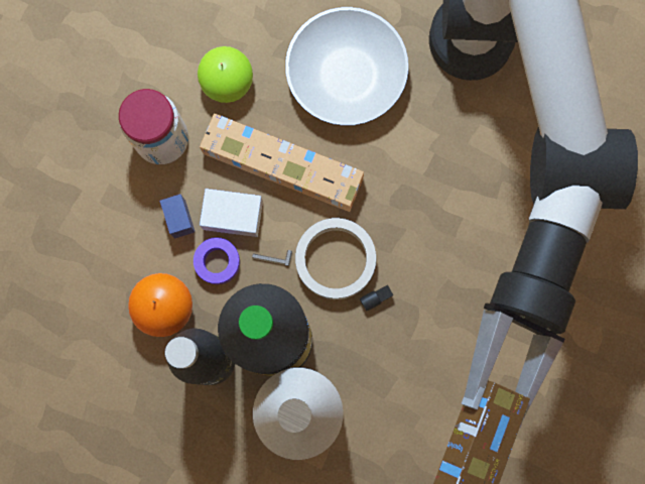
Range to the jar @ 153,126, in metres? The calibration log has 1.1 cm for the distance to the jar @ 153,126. That 1.1 cm doesn't fit this picture. I'd estimate 1.11 meters.
